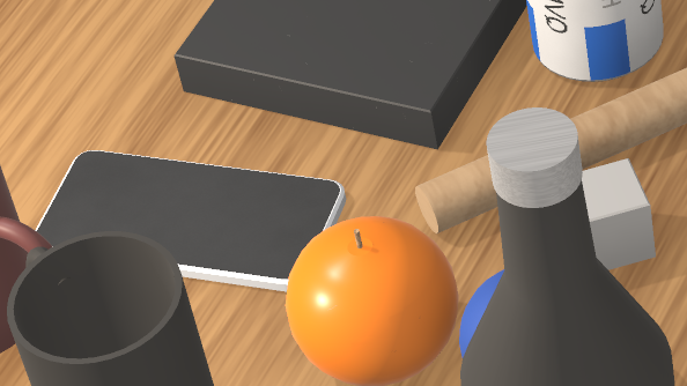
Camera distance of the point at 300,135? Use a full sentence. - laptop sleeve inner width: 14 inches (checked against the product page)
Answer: Along the camera's viewing axis, the point at 300,135 is 52.1 inches out.
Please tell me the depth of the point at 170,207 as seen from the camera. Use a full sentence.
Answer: The point at 170,207 is at a depth of 50.7 inches.
